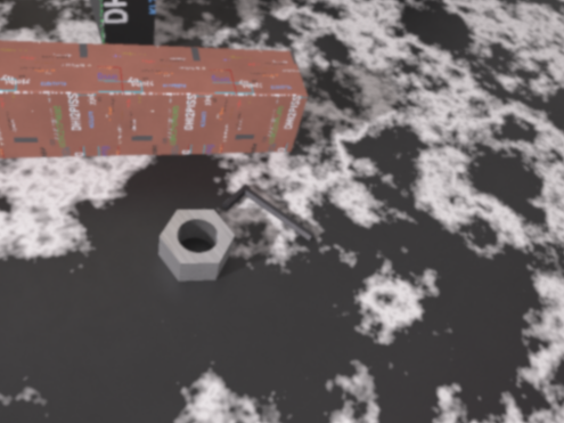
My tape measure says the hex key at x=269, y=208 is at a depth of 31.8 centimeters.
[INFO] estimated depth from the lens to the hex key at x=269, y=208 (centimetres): 31.8
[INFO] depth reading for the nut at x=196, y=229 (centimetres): 29.6
